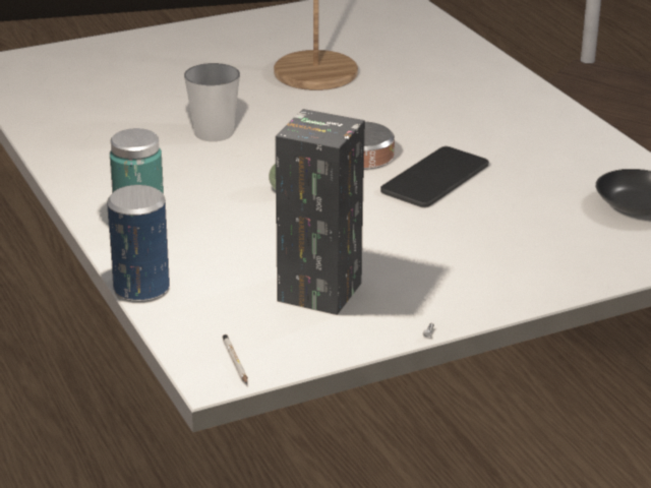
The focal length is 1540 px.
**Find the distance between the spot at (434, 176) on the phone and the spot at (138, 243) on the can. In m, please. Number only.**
0.47

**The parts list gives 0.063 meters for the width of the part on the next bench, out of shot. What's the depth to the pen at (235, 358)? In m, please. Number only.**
1.67

